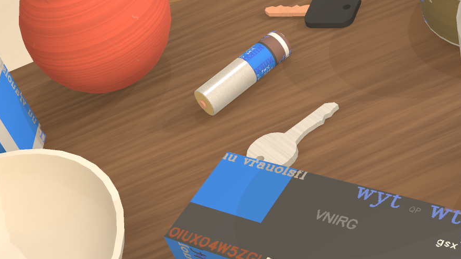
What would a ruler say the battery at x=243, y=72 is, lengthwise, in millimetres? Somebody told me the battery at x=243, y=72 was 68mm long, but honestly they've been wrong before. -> around 52mm
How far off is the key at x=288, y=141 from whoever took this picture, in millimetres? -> Maybe 375mm.
